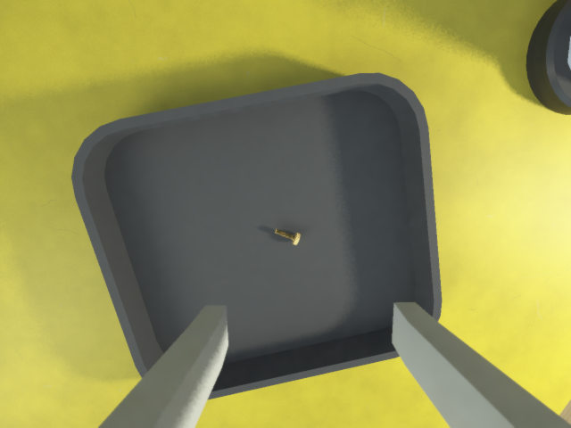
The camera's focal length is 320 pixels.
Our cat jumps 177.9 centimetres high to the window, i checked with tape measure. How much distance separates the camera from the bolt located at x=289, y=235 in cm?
Around 24.5 centimeters.

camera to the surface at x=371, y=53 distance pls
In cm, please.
22.8 centimeters.

